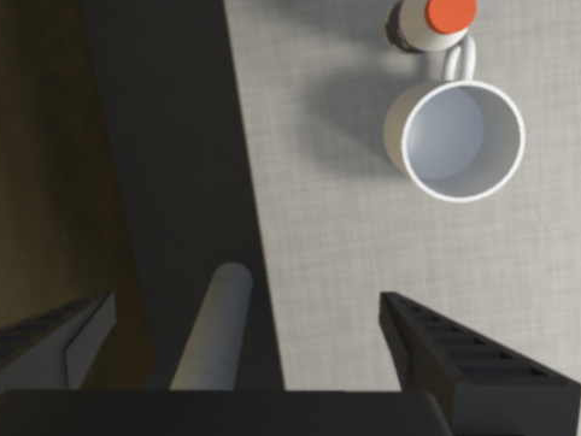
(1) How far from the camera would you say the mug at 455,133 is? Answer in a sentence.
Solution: The mug at 455,133 sits 456 mm from the camera.
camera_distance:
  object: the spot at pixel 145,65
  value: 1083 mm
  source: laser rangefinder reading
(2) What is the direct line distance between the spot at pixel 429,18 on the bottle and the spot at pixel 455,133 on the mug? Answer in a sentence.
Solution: The vector from the spot at pixel 429,18 on the bottle to the spot at pixel 455,133 on the mug has a length of 158 mm.
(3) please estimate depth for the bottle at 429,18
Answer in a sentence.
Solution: The bottle at 429,18 has a depth from the camera of 333 mm.
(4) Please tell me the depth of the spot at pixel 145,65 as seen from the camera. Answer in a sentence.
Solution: The distance from the camera to the spot at pixel 145,65 is 1083 mm.
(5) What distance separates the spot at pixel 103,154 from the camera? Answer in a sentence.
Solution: The spot at pixel 103,154 sits 1080 mm from the camera.
